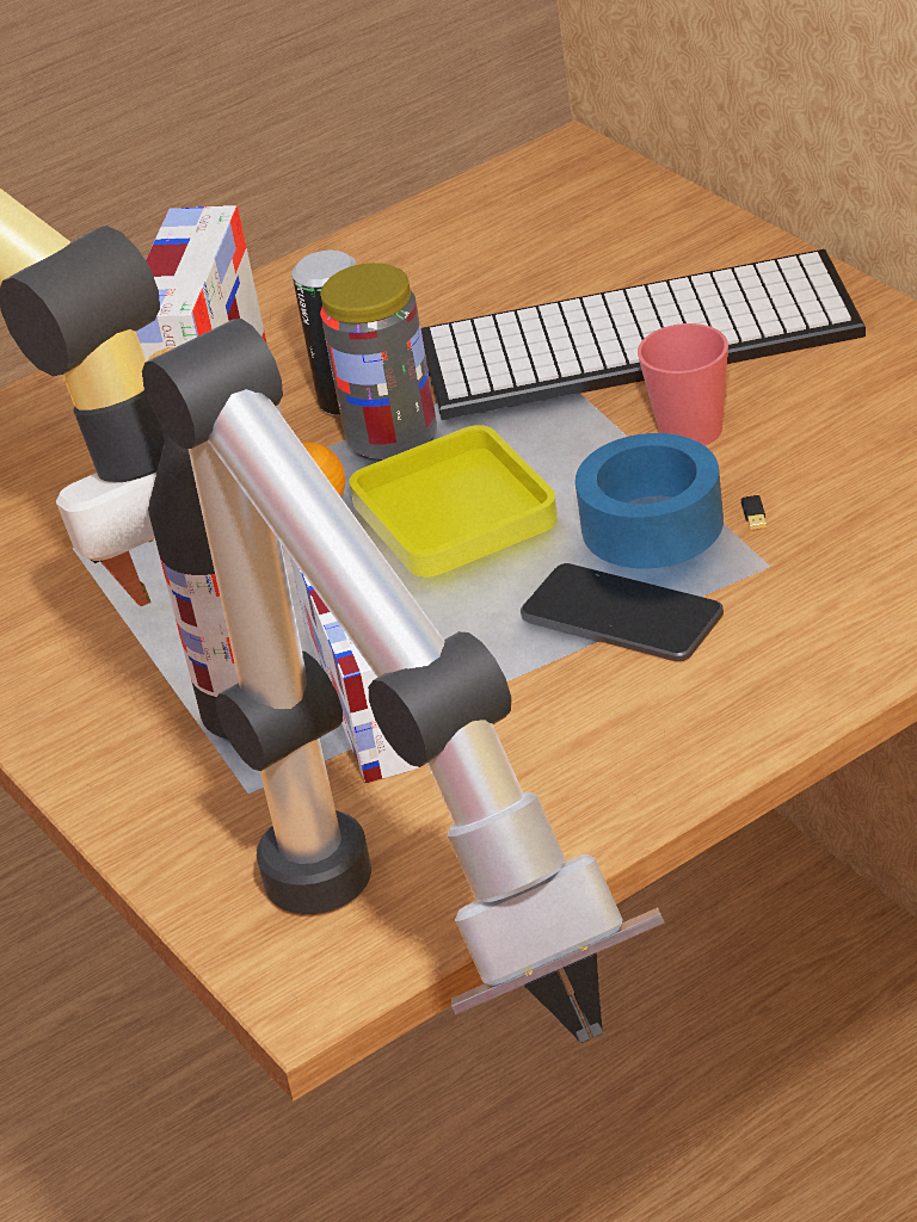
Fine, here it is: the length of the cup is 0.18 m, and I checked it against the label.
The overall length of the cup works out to 0.18 m.
